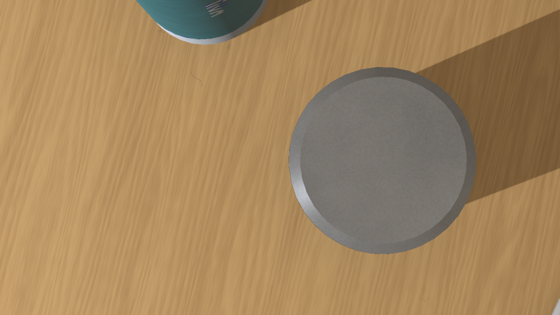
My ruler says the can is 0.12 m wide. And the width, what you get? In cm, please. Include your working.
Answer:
True size = 12.0 cm (given)
No estimate is needed, so the answer is 12.0 cm.
